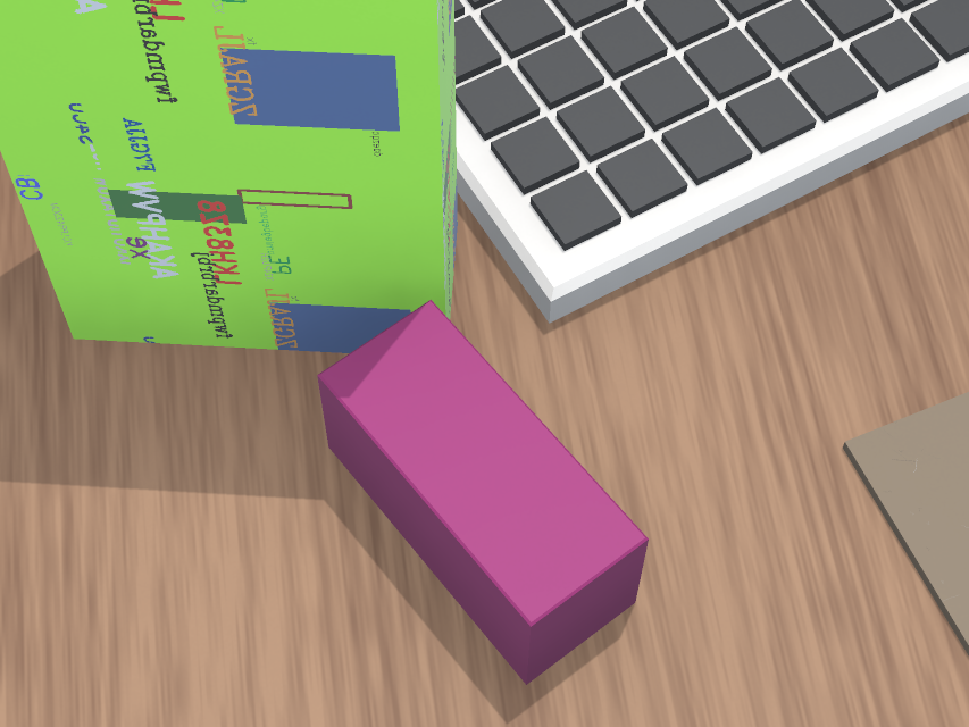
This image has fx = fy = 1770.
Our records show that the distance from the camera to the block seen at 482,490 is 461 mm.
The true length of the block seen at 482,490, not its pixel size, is 100 mm.
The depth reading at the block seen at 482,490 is 461 mm.
